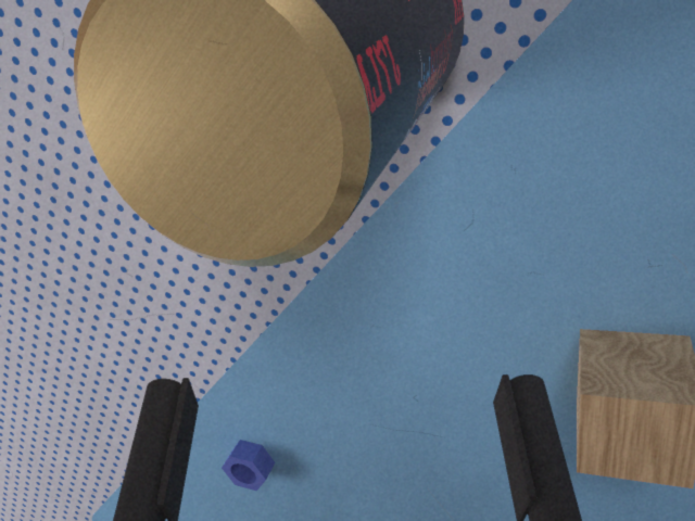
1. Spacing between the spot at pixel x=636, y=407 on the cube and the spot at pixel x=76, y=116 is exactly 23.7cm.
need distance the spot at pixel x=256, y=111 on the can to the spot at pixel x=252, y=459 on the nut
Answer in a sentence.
The distance from the spot at pixel x=256, y=111 on the can to the spot at pixel x=252, y=459 on the nut is 24.8cm.
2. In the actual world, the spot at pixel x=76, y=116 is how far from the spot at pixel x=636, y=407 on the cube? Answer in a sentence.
The straight-line distance between the spot at pixel x=636, y=407 on the cube and the spot at pixel x=76, y=116 is 23.7cm.
